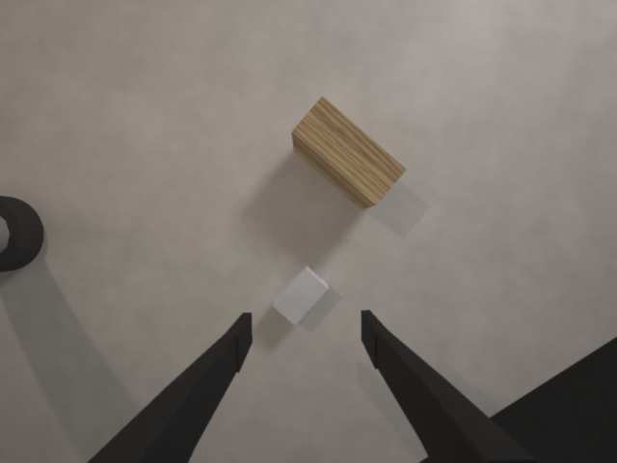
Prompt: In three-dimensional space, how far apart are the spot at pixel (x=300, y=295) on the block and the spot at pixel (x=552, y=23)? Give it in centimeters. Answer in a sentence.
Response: I get 46 cm.

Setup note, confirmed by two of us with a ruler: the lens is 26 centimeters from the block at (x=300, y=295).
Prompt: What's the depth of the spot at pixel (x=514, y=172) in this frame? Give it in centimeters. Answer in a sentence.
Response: That's 28.9 cm.

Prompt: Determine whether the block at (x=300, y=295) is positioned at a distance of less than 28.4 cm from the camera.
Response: yes

